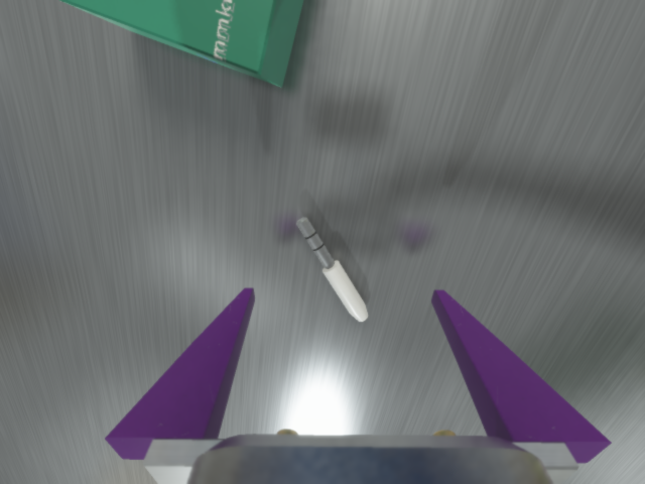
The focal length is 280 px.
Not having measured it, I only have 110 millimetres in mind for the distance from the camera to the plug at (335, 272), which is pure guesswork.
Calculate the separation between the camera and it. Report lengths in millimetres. 147 millimetres.
